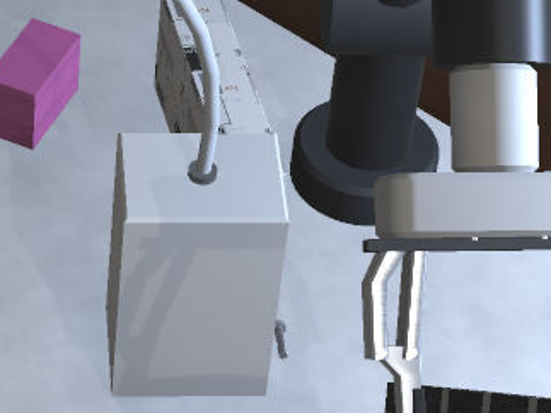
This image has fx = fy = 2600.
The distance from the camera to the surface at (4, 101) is 1.74 metres.
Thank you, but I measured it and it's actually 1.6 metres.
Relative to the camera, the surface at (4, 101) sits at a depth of 1.6 metres.
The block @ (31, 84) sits 1.59 metres from the camera.
